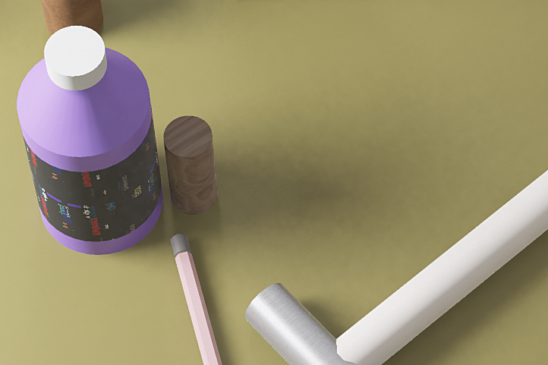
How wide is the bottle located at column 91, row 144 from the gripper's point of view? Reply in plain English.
roughly 7 cm
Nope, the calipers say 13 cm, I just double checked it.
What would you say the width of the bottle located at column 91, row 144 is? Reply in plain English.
13 cm
